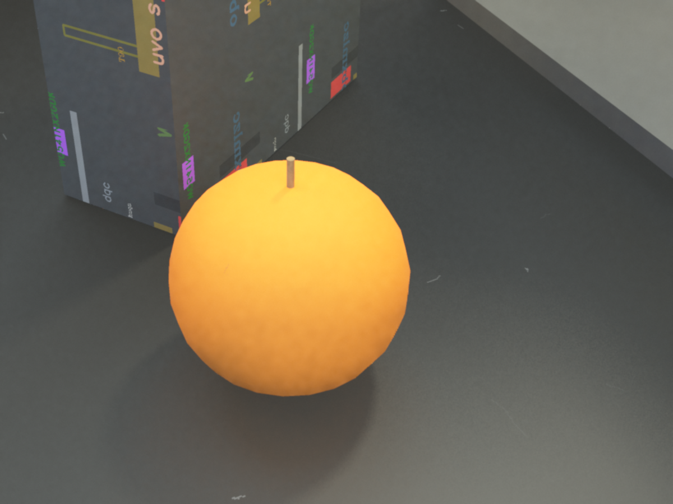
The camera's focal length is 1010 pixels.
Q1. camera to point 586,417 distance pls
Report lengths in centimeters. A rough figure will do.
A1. 34 cm.

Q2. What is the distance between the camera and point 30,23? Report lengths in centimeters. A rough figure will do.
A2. 56 cm.

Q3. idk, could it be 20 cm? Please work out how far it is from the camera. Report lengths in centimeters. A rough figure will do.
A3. 56 cm.

